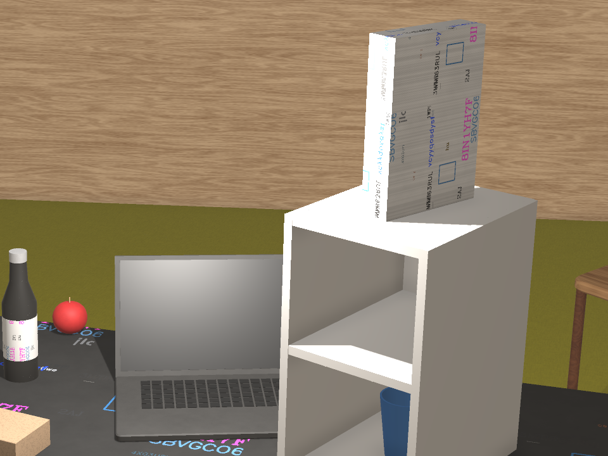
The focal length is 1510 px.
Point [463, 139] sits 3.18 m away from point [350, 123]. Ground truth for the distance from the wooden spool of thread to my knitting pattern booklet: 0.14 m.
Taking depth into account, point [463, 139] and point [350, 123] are 3.18 m apart.
